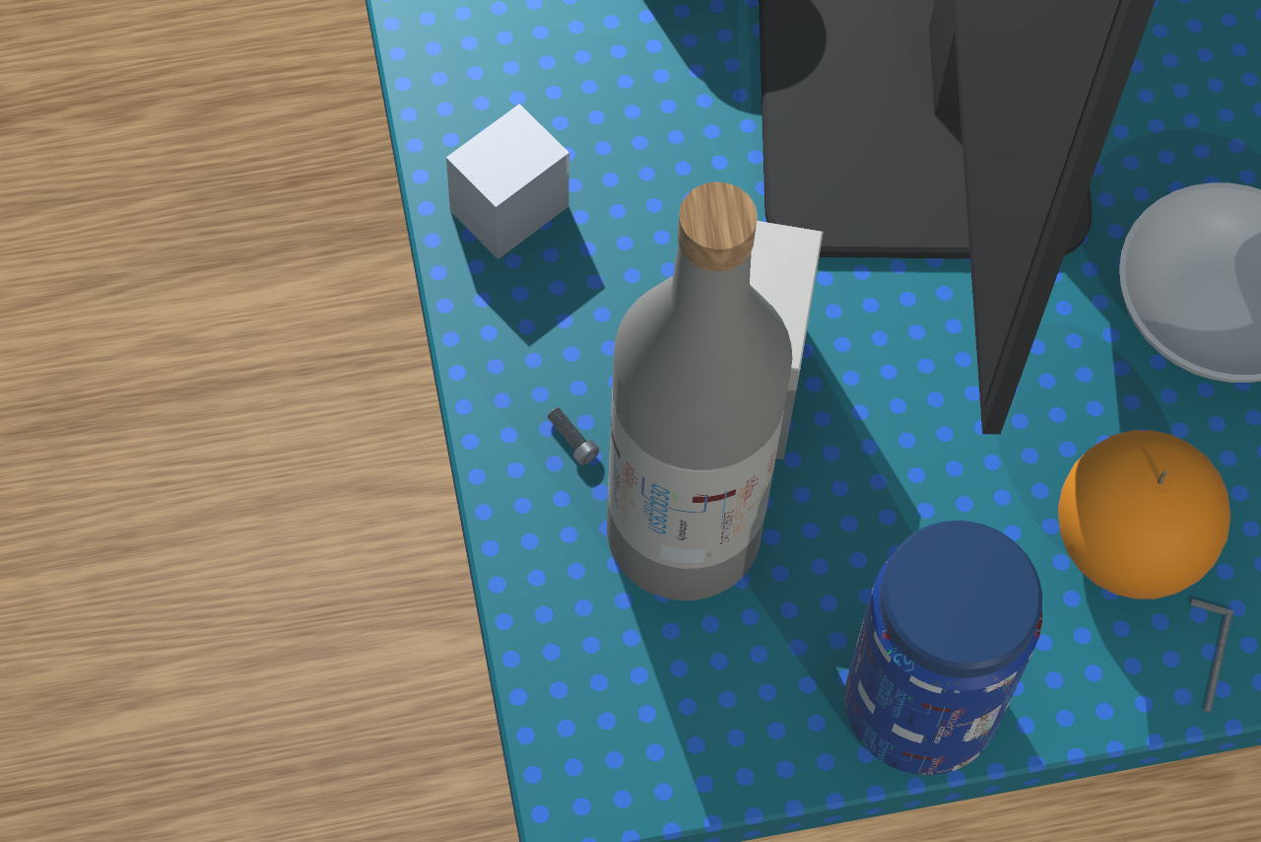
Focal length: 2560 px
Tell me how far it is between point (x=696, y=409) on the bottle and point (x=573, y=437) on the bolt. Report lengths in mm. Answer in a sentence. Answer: A straight line from point (x=696, y=409) on the bottle to point (x=573, y=437) on the bolt would be 210 mm long.
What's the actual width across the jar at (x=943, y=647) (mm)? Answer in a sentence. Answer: The jar at (x=943, y=647) has a width of 72 mm.
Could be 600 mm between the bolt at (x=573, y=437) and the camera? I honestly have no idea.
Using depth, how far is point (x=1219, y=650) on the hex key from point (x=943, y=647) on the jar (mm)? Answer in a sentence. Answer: The vector from point (x=1219, y=650) on the hex key to point (x=943, y=647) on the jar has a length of 214 mm.
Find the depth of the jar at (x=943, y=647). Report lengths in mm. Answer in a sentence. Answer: The jar at (x=943, y=647) is at a depth of 1081 mm.
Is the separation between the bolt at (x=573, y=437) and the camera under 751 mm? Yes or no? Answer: No
